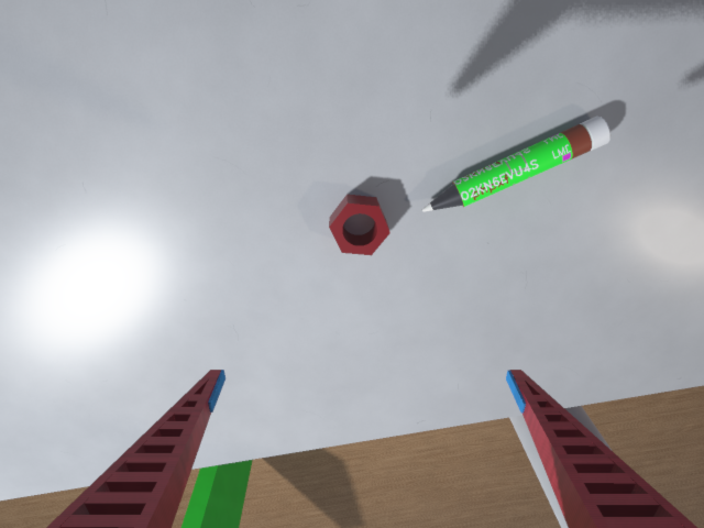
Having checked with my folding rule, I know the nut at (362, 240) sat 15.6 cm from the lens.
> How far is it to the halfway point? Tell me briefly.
It works out to 7.8 cm.
